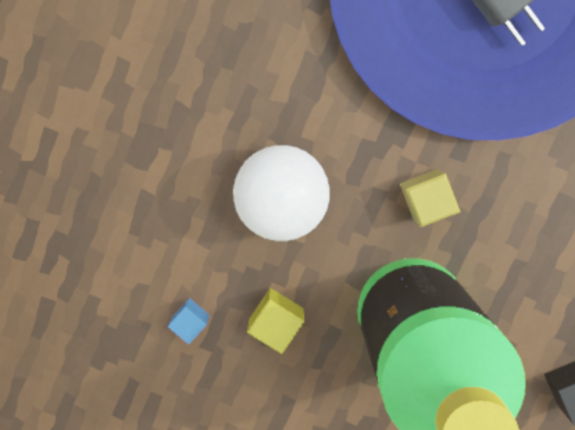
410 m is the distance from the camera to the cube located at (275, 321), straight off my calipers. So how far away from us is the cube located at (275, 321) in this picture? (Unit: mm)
Roughly 413 mm. The 410 m figure must have the wrong number or unit.
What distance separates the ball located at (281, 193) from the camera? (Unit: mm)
I'd estimate 369 mm.
